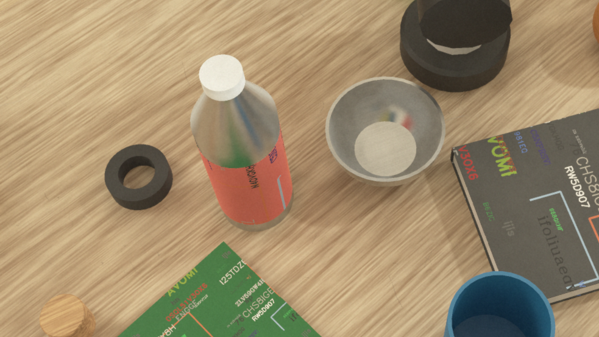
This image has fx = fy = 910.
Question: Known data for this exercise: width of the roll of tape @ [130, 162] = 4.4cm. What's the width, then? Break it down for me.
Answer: Physical size = 4.4 cm (as stated)
No estimate is needed, so the answer is 4.4 cm.
